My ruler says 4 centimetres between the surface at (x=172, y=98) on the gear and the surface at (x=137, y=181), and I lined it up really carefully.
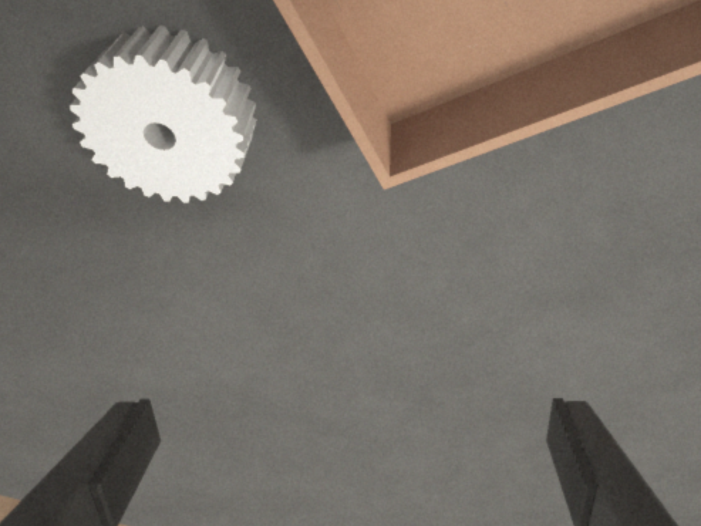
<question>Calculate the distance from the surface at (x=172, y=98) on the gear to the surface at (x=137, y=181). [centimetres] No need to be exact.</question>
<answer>Based on your figure, 4 centimetres.</answer>
